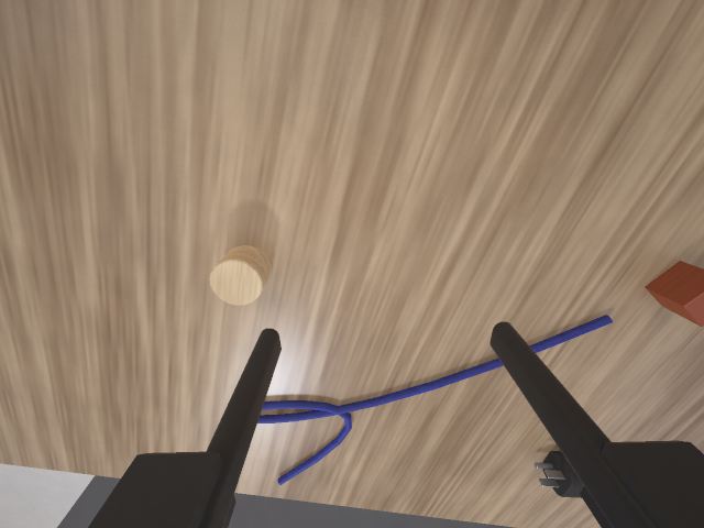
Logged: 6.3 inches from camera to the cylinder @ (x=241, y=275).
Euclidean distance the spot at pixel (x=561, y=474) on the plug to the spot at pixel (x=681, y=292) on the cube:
7.4 inches
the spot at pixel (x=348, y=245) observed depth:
7.1 inches
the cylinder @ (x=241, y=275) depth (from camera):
6.3 inches
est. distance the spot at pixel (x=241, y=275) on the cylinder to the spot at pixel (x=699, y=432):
17.2 inches
